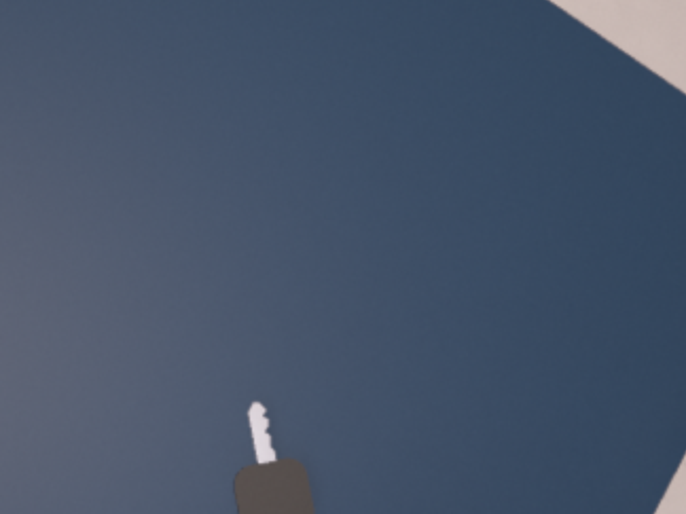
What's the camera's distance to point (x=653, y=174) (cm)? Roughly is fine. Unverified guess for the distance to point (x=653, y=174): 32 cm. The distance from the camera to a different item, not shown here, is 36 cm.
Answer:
about 41 cm
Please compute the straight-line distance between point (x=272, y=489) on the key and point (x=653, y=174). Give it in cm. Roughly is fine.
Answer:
about 19 cm
